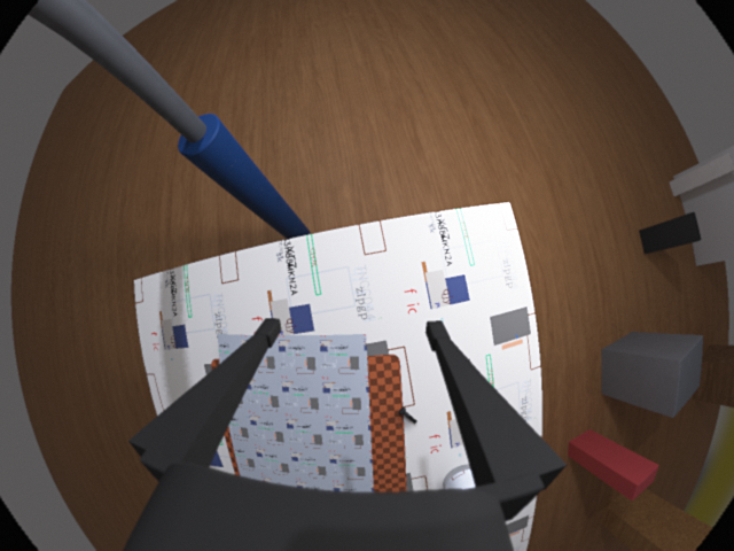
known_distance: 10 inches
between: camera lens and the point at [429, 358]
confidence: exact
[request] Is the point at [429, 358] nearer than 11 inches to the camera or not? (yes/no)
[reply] Yes
